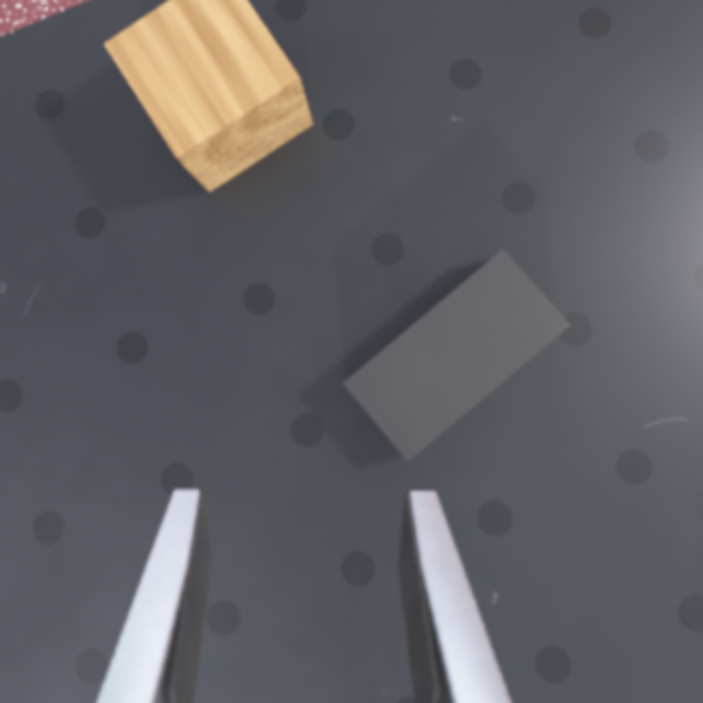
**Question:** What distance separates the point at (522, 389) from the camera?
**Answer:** 26.5 cm

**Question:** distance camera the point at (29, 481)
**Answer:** 27.1 cm

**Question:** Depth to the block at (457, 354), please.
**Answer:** 24.6 cm

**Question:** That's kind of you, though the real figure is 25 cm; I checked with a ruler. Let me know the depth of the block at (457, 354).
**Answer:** 25 cm

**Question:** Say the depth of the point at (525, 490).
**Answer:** 26.9 cm

